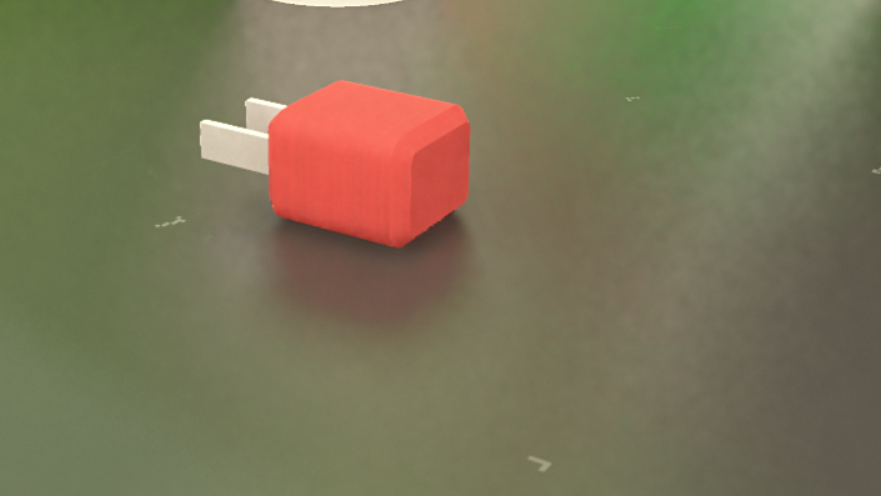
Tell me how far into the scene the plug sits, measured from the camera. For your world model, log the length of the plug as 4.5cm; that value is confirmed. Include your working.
True size ≈ 4.5 cm, as given
Edge pixels: (200, 128), (468, 185)
Size in pixels = sqrt((468 - 200)^2 + (185 - 128)^2) = 274 px
Focal length ≈ 1630 px
Distance from the camera = focal length * true size / size in pixels = 1630 * 4.5 / 274 = 26.8 cm
